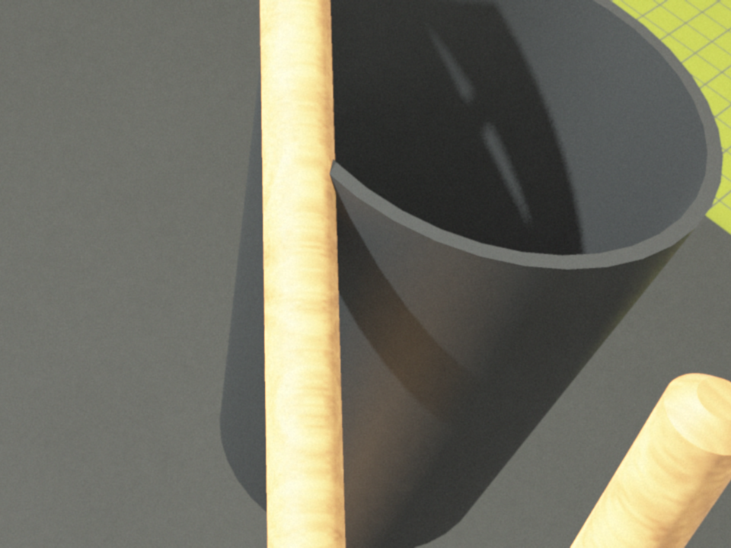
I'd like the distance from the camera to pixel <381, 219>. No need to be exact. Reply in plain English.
The z-distance from the camera to pixel <381, 219> is 27 cm.

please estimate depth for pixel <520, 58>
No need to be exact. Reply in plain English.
Along the camera's viewing axis, pixel <520, 58> is 34 cm out.

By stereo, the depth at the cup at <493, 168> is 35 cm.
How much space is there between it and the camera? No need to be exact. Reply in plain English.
The z-distance from the camera to the cup at <493, 168> is 35 cm.

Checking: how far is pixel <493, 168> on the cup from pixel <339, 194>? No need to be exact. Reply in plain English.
A straight line from pixel <493, 168> on the cup to pixel <339, 194> would be 9 cm long.

